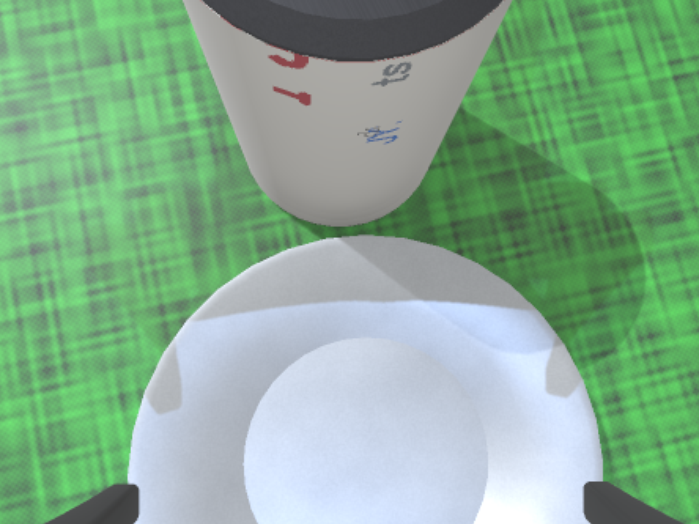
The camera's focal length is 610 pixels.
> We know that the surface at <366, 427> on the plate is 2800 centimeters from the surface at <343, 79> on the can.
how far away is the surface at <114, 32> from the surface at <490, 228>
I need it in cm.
15 centimeters
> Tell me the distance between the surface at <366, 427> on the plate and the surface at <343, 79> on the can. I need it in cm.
It looks closer to 12.6 centimeters, so I'd double-check that 2800 centimeters.
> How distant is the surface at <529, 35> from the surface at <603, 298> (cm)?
10 centimeters
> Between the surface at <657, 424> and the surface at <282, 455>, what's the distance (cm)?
12.6 centimeters
